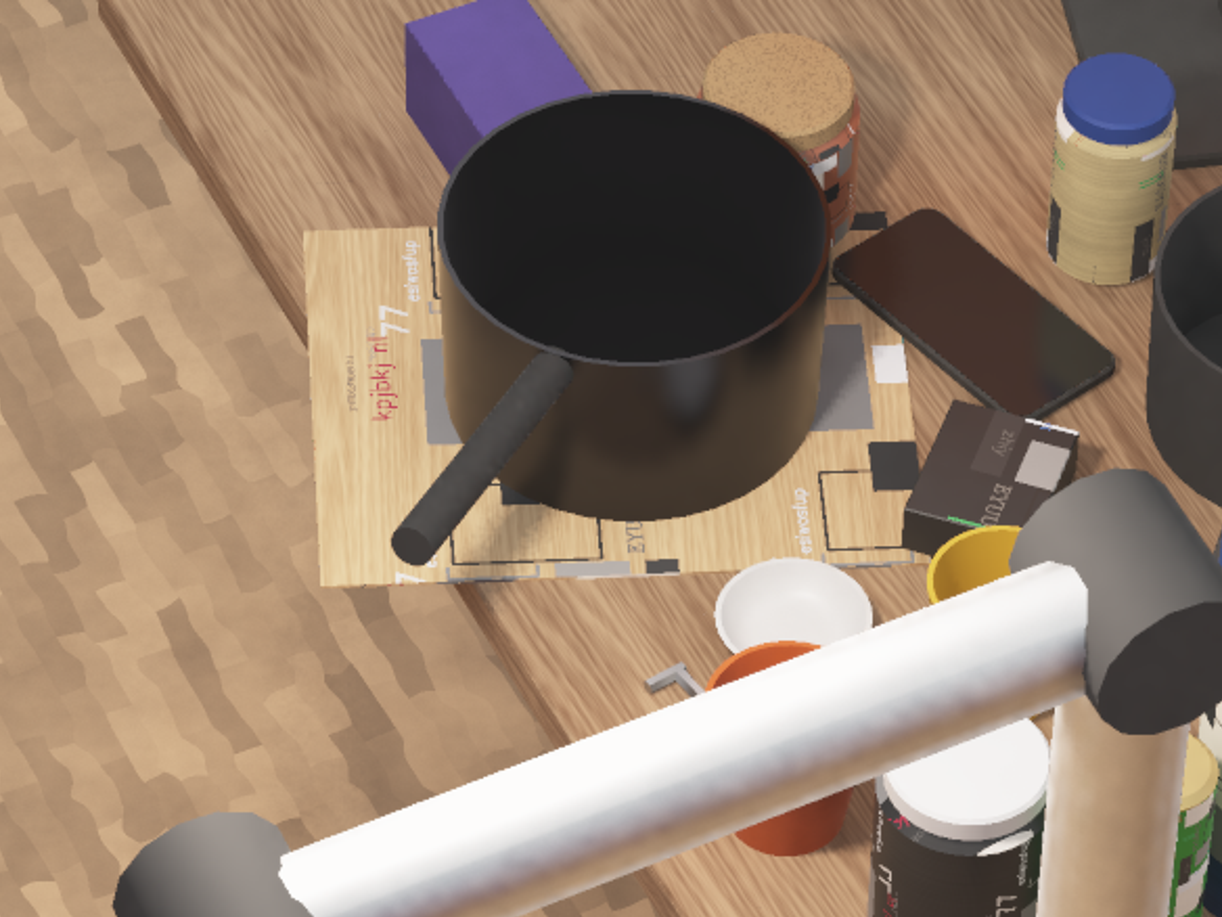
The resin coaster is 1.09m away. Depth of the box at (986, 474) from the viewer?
It's roughly 3.38m from the lens.

